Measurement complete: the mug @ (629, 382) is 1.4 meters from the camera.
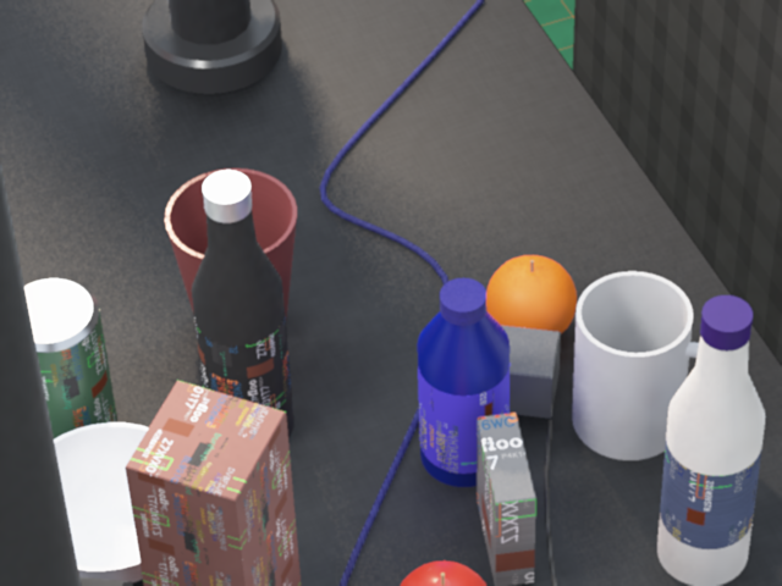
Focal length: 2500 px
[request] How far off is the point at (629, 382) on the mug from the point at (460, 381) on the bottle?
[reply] 0.1 meters.
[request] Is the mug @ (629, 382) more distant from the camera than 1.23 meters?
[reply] Yes.
